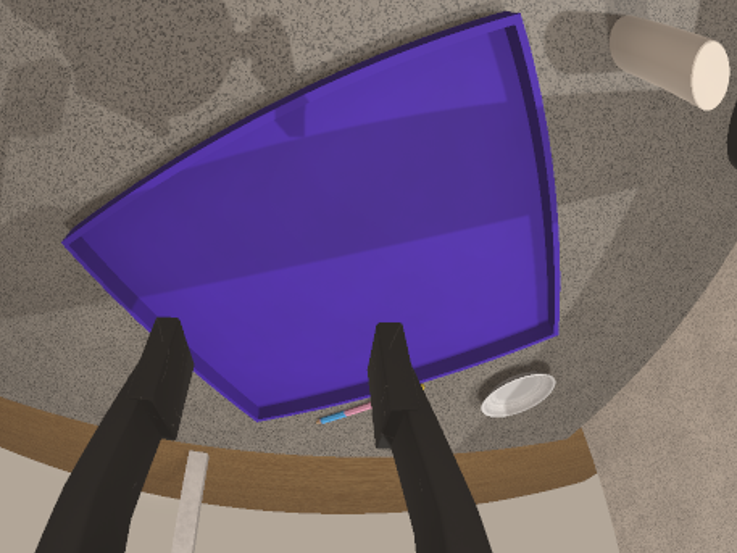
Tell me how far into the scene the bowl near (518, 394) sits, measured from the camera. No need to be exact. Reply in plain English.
The bowl near (518, 394) is at a depth of 41 cm.

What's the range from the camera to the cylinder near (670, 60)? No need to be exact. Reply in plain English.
The depth of the cylinder near (670, 60) is 13 cm.

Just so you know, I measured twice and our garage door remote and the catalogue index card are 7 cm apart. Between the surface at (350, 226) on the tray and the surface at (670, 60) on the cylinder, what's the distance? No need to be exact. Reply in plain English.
The 3D distance between the surface at (350, 226) on the tray and the surface at (670, 60) on the cylinder comes to 21 cm.

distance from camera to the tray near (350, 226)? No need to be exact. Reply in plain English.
Measured from the camera, the tray near (350, 226) is 24 cm away.

